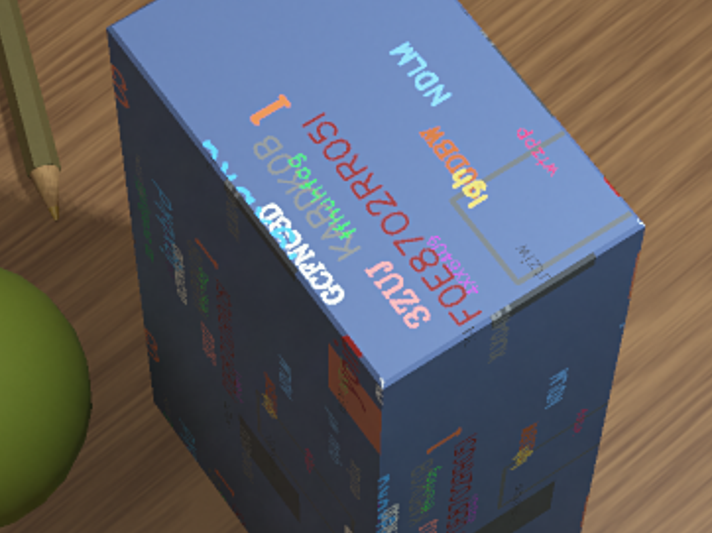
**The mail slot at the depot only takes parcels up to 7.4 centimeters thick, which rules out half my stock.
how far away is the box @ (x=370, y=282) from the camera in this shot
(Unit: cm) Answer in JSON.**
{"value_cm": 49.5}

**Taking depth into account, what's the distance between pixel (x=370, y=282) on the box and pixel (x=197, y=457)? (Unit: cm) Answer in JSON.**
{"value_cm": 16.7}

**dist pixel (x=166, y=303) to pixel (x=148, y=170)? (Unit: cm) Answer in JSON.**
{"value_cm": 5.5}

